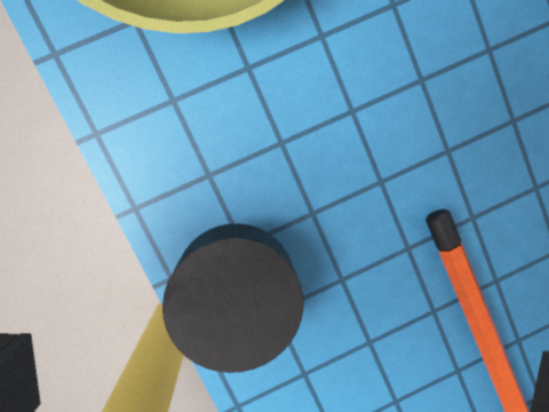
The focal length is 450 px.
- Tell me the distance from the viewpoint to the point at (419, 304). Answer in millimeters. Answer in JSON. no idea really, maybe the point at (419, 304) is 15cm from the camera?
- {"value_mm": 170}
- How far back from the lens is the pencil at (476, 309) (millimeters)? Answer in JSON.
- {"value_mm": 163}
